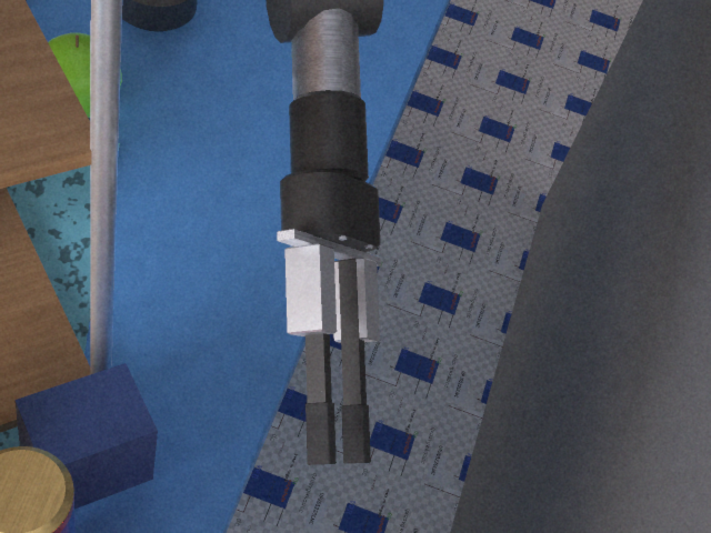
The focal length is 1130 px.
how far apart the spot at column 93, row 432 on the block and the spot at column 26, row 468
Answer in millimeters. 96
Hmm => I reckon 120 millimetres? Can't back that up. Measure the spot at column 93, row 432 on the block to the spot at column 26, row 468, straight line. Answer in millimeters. 96
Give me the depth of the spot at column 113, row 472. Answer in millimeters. 682
